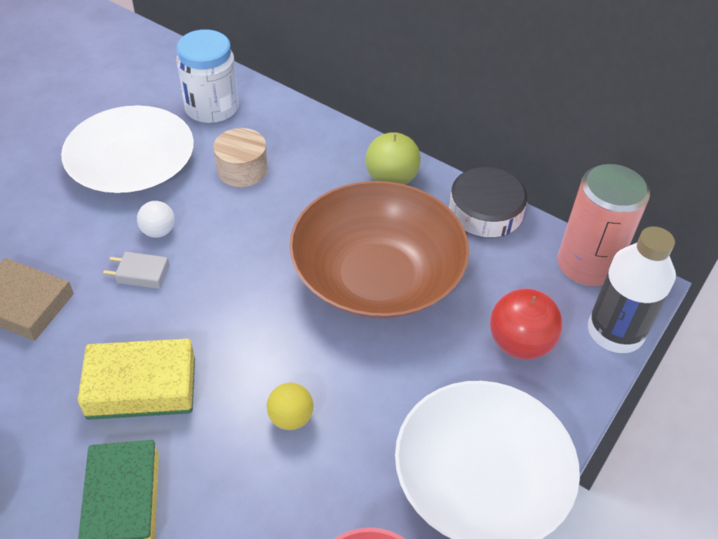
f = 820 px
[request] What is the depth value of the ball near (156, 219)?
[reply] 87.6 cm
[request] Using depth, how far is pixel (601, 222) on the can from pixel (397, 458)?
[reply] 30.6 cm
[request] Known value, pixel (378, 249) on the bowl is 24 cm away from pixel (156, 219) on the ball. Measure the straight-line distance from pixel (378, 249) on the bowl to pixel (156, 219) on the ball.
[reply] 24 cm
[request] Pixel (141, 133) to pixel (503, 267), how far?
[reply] 46.5 cm
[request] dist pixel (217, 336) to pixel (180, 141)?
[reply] 28.1 cm
